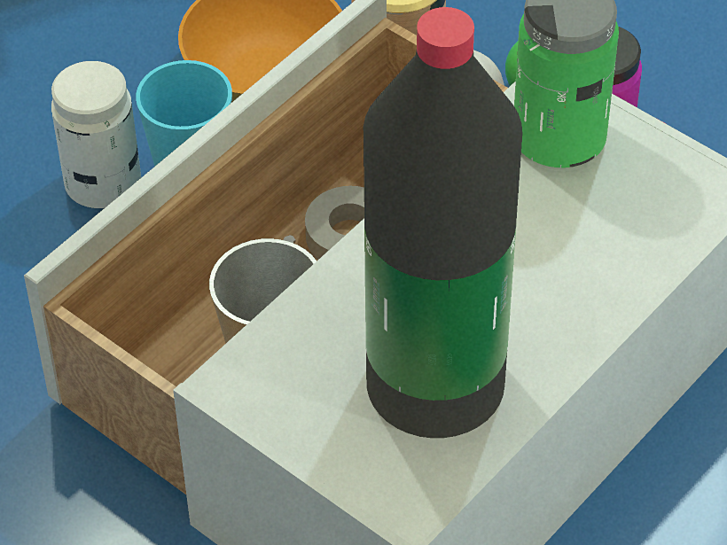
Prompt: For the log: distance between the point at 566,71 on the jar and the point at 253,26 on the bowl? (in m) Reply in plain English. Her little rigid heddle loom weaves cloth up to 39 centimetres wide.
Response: Approximately 0.44 m.

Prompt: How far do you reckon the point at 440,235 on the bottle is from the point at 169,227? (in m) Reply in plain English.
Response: Roughly 0.37 m in a straight line.

